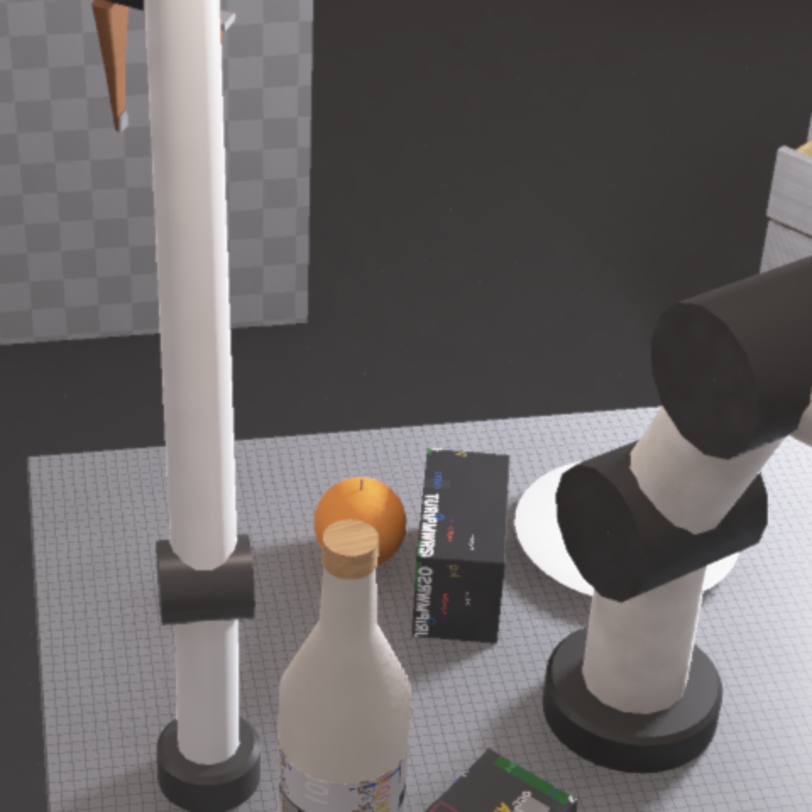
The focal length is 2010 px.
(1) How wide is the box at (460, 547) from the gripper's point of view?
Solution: 6.1 cm
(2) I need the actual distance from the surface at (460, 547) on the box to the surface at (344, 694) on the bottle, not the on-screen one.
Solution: 32.3 cm
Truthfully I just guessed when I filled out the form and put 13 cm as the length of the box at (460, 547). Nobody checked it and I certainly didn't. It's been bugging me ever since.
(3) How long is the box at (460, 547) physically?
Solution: 14.2 cm
